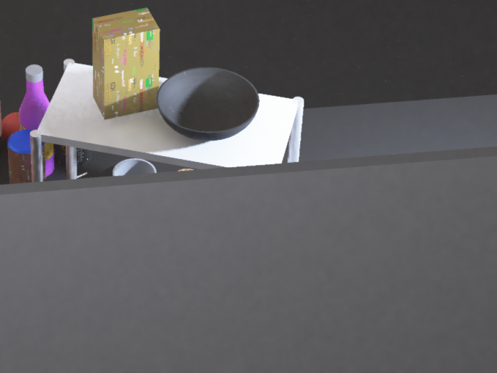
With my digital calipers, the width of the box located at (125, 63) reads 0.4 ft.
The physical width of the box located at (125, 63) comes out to 0.4 ft.
